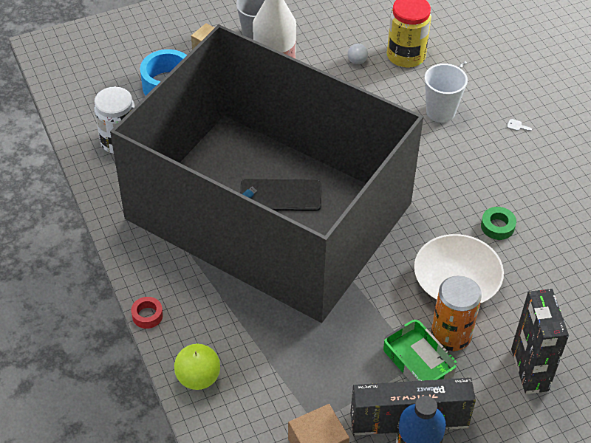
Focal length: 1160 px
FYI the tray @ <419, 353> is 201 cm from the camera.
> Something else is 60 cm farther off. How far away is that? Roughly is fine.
261 cm
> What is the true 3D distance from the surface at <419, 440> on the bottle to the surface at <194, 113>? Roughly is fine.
roughly 82 cm
